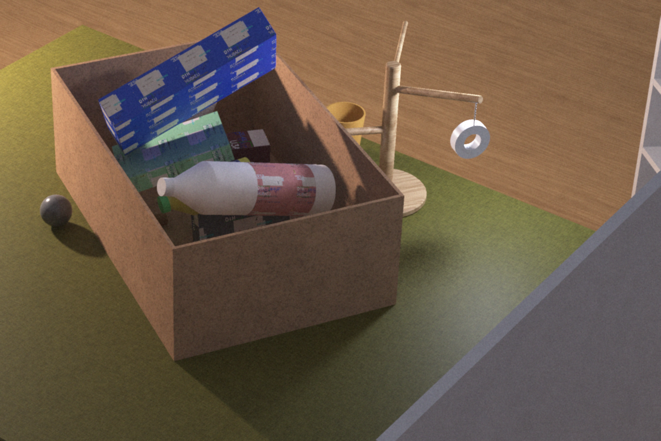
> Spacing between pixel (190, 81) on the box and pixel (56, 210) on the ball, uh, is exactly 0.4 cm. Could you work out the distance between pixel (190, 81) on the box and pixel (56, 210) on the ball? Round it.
I think there's been a mix-up: it looks like 0.4 m, not 0.4 cm.
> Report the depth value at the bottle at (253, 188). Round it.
Around 2.9 m.
